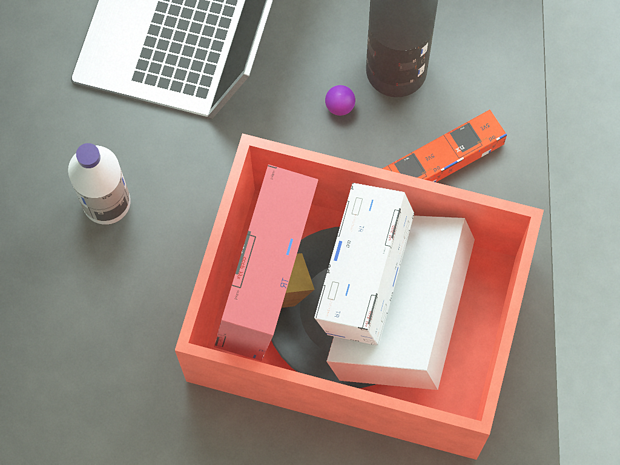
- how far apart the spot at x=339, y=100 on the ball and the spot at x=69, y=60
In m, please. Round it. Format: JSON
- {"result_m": 0.4}
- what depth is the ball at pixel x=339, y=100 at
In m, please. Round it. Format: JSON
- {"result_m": 2.2}
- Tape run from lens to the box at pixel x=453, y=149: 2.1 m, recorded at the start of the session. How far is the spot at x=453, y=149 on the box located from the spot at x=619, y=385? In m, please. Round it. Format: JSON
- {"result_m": 1}
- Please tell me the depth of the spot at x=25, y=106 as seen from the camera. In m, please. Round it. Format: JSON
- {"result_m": 2.2}
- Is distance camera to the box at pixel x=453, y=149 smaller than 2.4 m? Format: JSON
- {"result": true}
